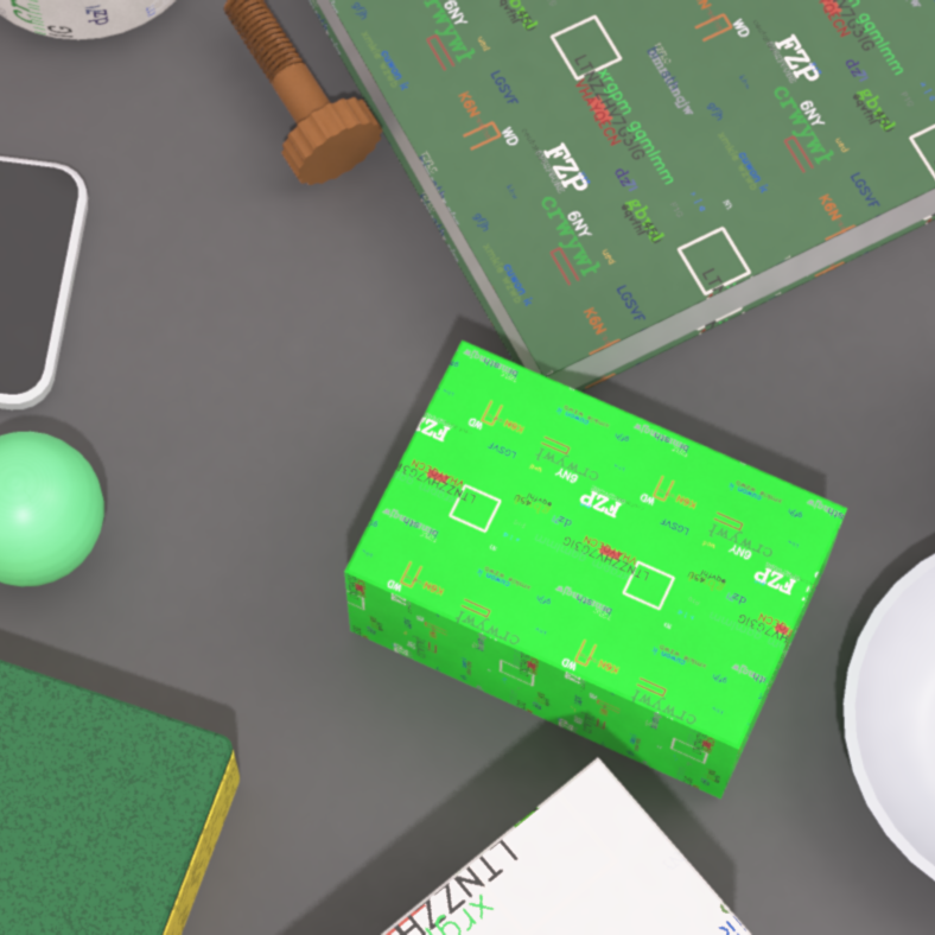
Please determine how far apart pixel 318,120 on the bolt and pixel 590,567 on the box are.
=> From pixel 318,120 on the bolt to pixel 590,567 on the box it is 0.165 m.
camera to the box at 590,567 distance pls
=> The distance from the camera to the box at 590,567 is 0.799 m.
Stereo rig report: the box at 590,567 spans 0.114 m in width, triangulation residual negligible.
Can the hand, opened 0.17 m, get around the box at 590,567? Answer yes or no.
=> yes
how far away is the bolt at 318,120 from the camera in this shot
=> The camera sees the bolt at 318,120 at a depth of 0.876 m.
